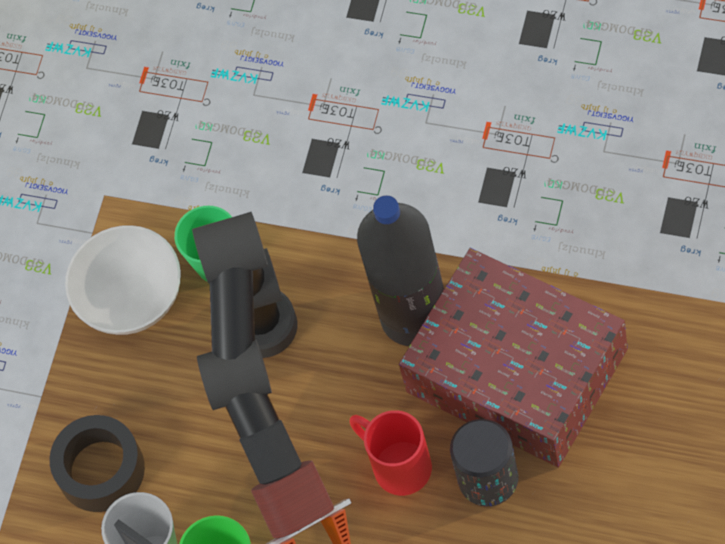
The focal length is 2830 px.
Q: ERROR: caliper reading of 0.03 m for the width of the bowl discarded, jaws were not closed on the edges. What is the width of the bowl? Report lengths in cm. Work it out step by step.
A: Distance: about 361.3 cm
Opposite edges: (83, 320), (164, 239)
Size in the image = sqrt((164 - 83)^2 + (320 - 239)^2) = 115 px
True size = distance * size in the image / focal length = 361.3 * 115 / 2830 = 14.7 cm
